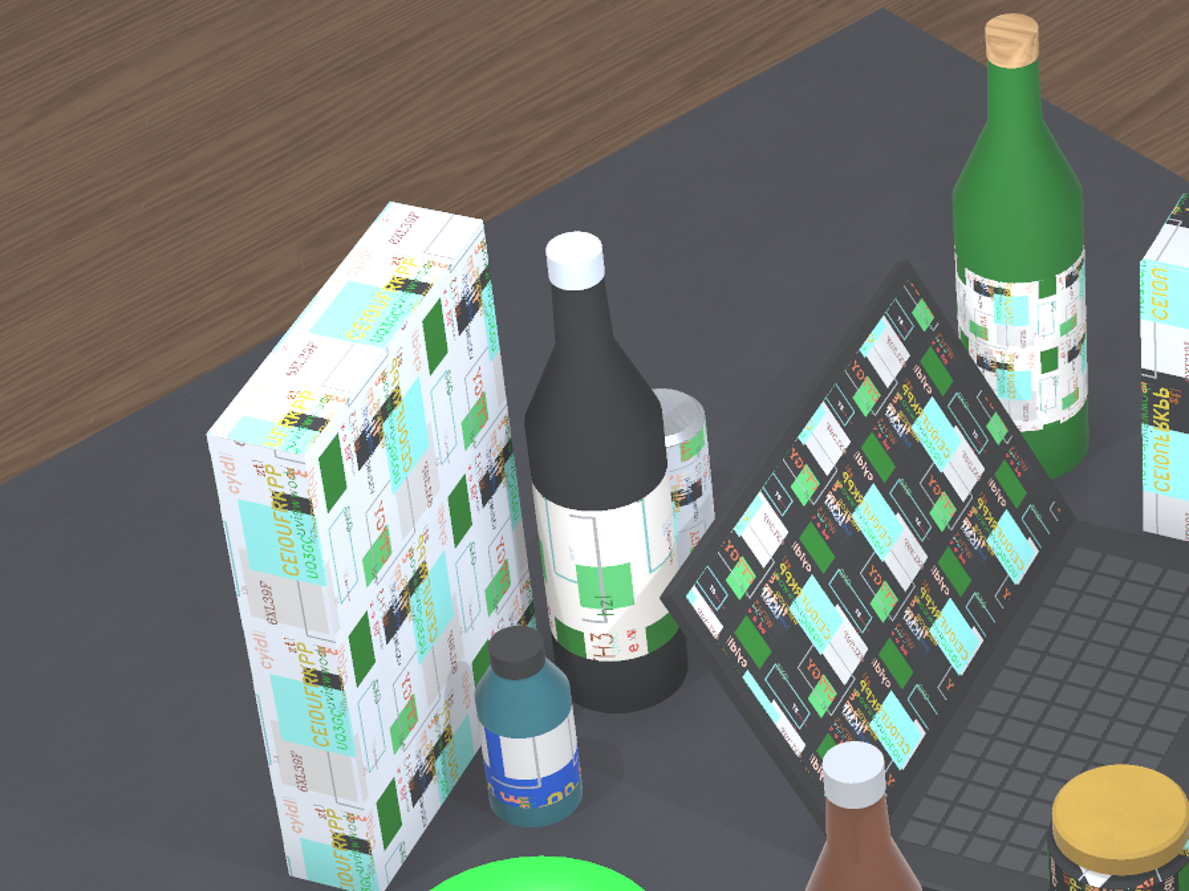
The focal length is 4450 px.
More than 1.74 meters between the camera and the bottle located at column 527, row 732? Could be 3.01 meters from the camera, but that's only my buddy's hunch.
yep
